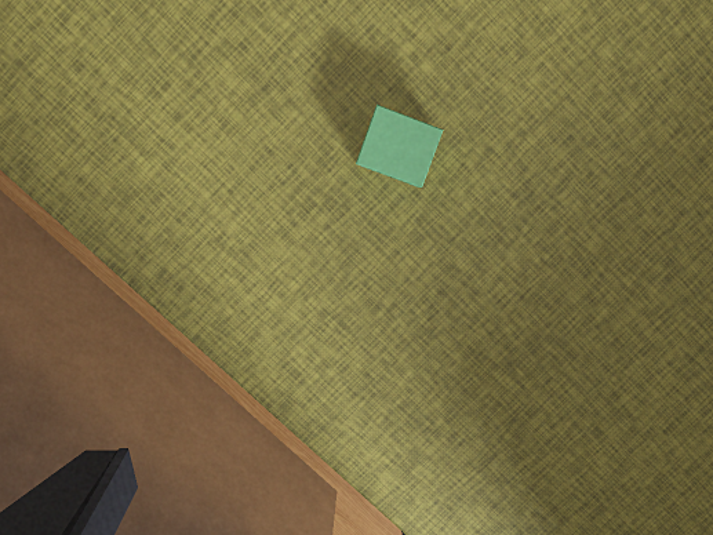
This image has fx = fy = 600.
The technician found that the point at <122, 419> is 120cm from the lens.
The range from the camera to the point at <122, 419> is 120cm.
